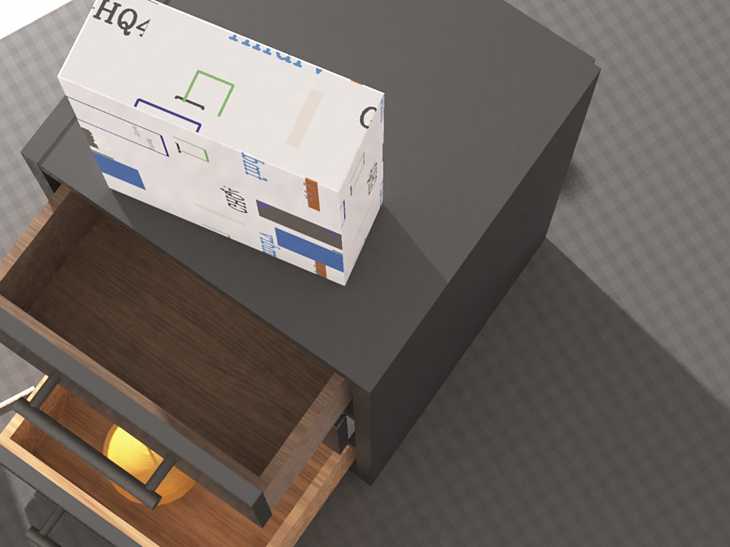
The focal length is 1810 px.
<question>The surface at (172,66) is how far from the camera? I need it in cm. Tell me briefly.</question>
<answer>Maybe 99.2cm.</answer>
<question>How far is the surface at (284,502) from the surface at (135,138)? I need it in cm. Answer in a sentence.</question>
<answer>They're about 55.9cm apart.</answer>
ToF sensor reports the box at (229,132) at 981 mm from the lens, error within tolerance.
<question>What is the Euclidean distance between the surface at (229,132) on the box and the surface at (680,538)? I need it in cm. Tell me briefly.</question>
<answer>71.5cm</answer>
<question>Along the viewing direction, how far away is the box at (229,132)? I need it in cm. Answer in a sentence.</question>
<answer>It's 98.1cm.</answer>
